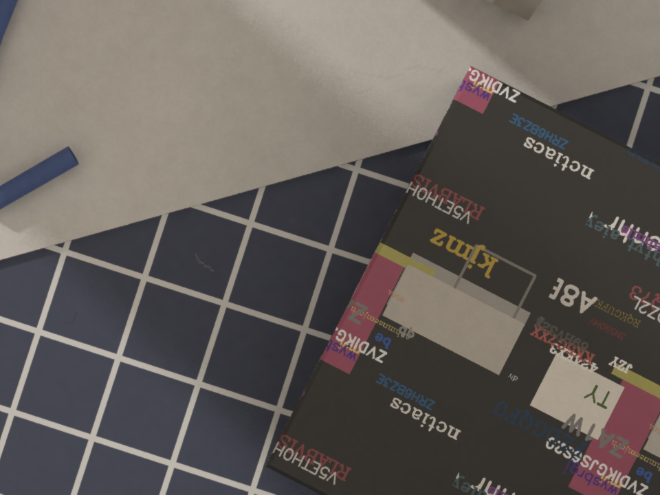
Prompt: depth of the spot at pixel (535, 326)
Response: 0.359 m

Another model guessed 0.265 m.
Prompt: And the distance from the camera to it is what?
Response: 0.359 m

